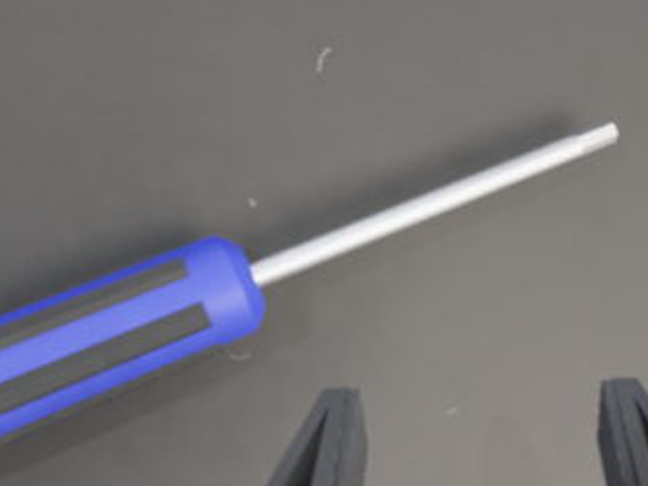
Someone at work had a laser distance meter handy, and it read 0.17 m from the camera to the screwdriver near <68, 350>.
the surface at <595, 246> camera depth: 0.215 m.
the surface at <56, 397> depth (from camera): 0.172 m.
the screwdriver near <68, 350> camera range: 0.17 m.
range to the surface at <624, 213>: 0.218 m.
